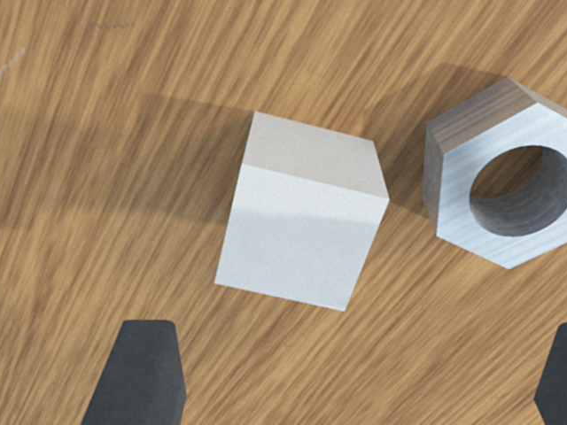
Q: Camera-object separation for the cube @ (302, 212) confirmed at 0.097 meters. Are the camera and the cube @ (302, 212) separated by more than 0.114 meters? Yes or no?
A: no
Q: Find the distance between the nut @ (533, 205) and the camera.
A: 0.115 meters
